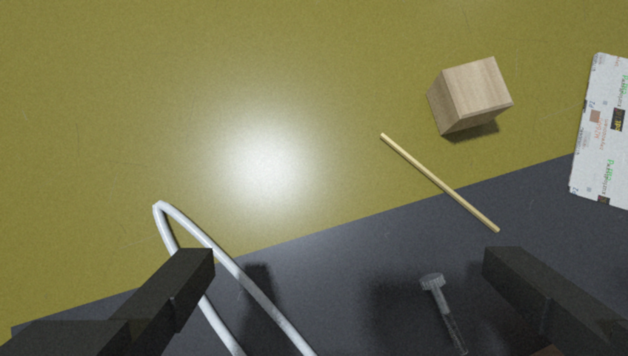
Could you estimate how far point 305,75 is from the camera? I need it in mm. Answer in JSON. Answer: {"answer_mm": 173}
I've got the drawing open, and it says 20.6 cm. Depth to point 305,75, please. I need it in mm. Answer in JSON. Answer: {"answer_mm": 206}
